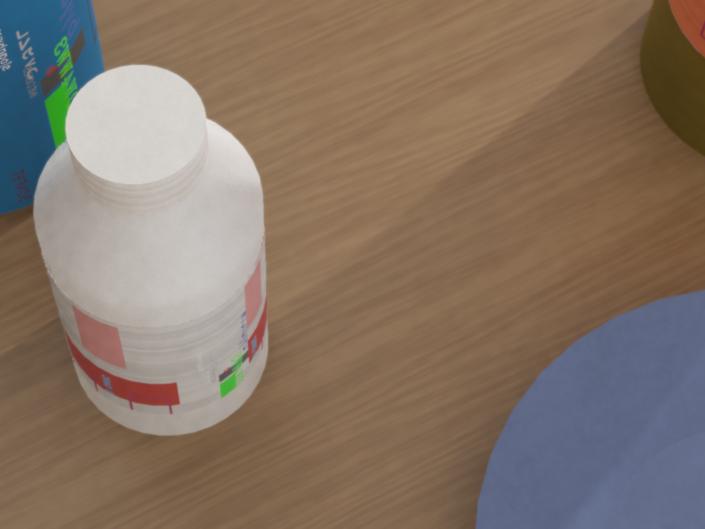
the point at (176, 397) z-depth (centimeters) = 43
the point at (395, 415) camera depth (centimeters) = 46
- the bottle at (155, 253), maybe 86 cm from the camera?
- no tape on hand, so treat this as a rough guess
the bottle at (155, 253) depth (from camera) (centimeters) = 37
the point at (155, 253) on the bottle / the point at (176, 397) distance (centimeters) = 7
